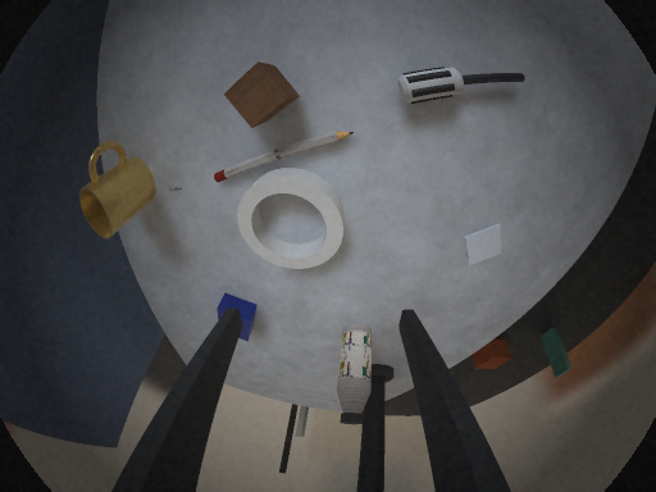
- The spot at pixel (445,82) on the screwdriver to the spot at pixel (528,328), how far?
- 247.4cm.
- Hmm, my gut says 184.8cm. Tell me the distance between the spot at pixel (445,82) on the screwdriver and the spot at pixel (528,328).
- 247.4cm.
